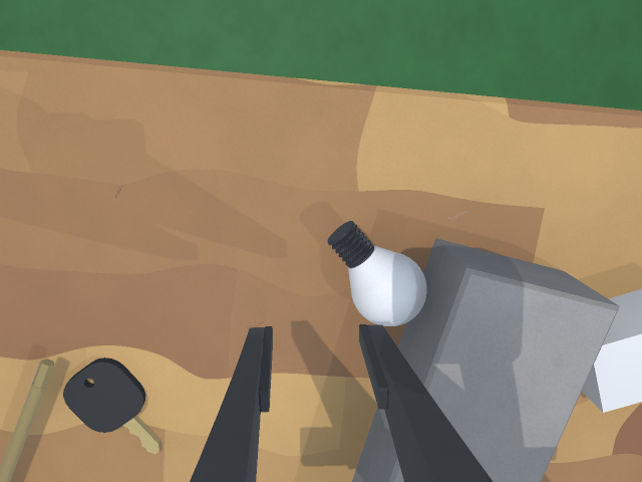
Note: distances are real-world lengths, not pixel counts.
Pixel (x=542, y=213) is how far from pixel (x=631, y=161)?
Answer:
3.5 centimeters
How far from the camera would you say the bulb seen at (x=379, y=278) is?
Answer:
17.8 centimeters
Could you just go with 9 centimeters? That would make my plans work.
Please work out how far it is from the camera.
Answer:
17.8 centimeters
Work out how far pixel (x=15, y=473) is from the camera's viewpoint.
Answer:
21.5 centimeters
